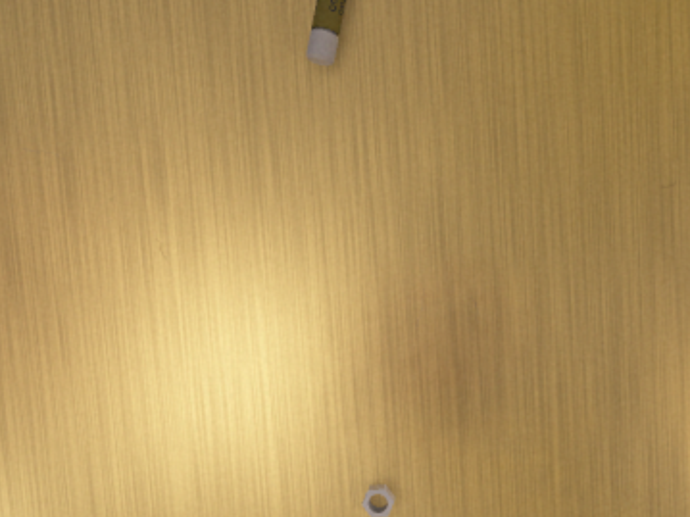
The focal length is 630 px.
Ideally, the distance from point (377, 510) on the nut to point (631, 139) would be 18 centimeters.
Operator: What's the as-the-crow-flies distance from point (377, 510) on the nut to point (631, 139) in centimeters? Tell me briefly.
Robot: I get 15 centimeters.
